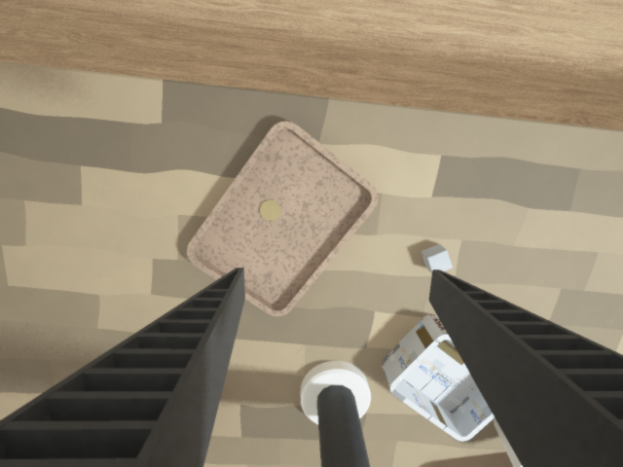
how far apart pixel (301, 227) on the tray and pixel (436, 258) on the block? around 157 mm
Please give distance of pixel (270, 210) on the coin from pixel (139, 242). around 155 mm
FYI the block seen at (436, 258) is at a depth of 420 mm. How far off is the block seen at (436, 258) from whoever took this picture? 420 mm
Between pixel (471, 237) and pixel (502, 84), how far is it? around 766 mm
